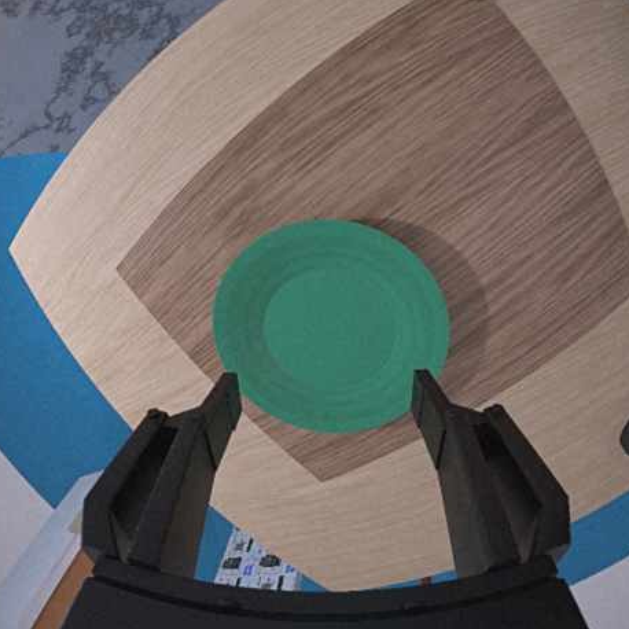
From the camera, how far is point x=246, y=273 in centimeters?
30.5 centimeters
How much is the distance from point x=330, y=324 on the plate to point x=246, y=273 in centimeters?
9.1 centimeters
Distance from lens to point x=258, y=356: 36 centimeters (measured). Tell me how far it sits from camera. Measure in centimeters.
36 centimeters
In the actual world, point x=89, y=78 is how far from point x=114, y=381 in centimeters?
50 centimeters
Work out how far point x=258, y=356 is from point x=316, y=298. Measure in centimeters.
9 centimeters
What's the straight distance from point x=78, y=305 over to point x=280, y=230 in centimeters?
30.7 centimeters
